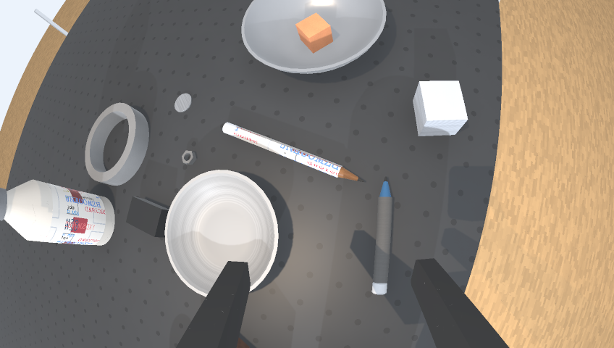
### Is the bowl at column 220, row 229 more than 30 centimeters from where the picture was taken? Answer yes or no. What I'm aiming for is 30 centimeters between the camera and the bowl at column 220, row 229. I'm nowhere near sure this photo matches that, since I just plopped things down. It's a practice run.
No

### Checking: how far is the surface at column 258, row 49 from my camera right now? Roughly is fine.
Roughly 25 centimeters

